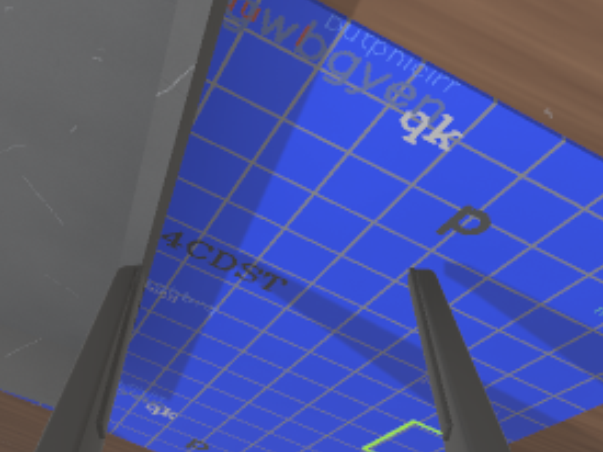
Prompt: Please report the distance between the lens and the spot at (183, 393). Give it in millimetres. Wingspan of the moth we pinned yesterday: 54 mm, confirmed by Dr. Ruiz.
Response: The z-distance from the camera to the spot at (183, 393) is 259 mm.

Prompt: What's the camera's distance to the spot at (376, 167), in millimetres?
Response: Seen from the camera, the spot at (376, 167) lies at a depth of 149 mm.

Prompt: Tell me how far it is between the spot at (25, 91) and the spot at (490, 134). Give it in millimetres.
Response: The direct distance between the spot at (25, 91) and the spot at (490, 134) works out to 102 mm.

